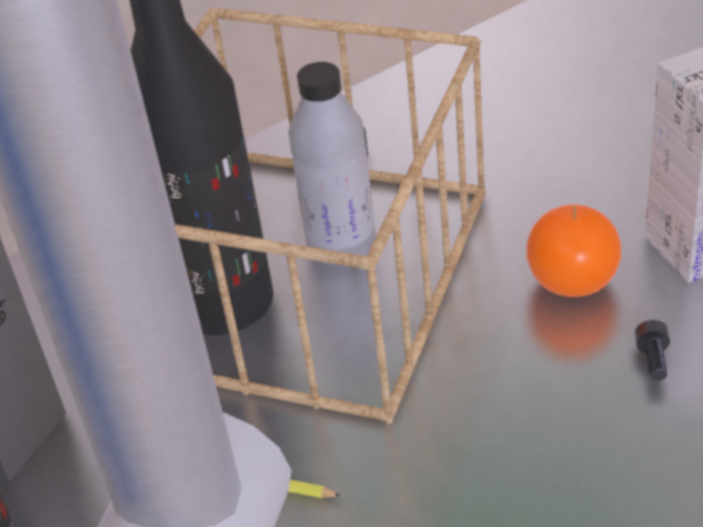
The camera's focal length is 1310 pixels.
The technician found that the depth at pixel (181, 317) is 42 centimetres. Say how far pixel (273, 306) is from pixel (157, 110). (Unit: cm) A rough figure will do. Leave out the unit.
16

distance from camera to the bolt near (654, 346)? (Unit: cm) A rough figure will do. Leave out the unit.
69

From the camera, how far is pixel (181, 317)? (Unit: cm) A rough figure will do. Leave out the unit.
42

